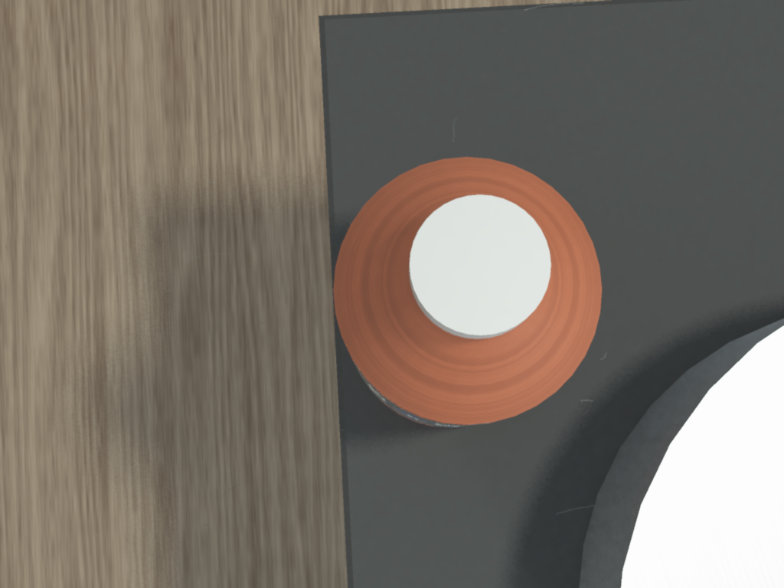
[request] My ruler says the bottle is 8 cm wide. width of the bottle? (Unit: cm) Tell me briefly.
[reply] 8 centimetres wide.
